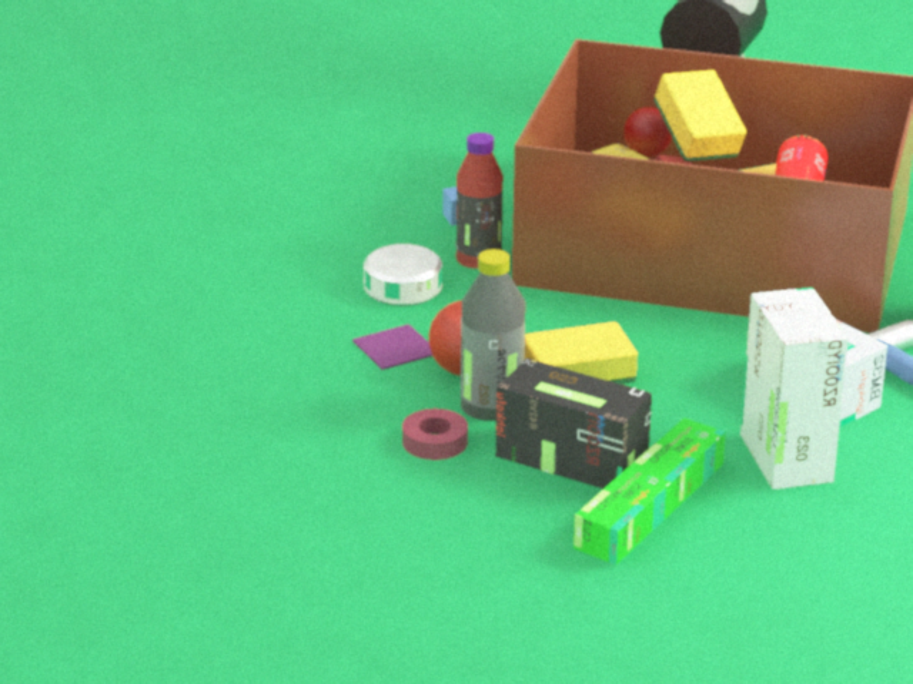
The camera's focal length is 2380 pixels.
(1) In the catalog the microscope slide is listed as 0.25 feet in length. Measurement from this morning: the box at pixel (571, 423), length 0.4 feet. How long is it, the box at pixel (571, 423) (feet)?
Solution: 0.4
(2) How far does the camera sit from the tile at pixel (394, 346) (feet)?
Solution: 6.6
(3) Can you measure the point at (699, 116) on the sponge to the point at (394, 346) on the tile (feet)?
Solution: 1.2
